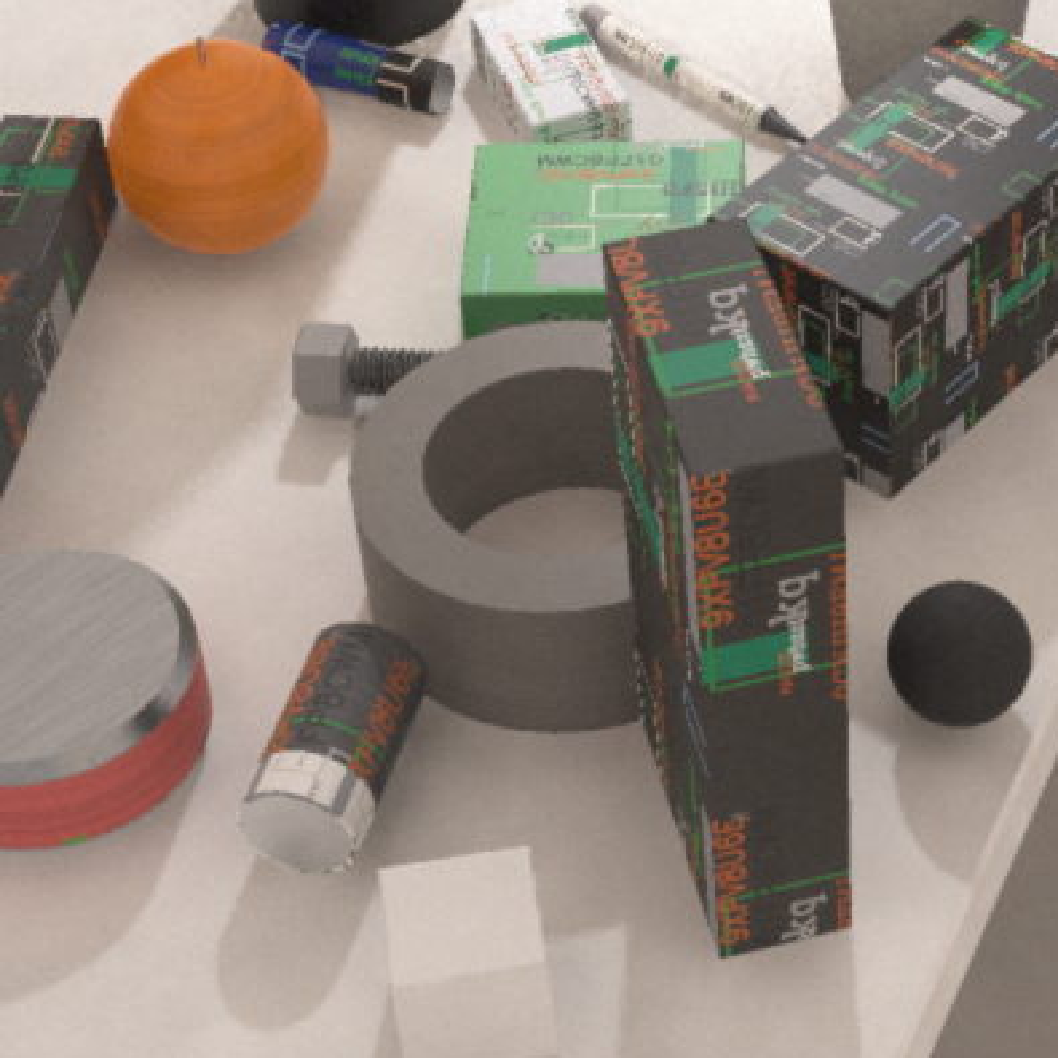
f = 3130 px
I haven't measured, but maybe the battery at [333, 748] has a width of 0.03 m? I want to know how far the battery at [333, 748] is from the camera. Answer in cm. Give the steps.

True size ≈ 3.1 cm
Endpoints: (278, 723), (388, 772)
Size in the image = √((388 - 278)² + (772 - 723)²) = 120 px
Distance = focal length · true size / size in the image = 3130 · 3.1 / 120 = 80.9 cm
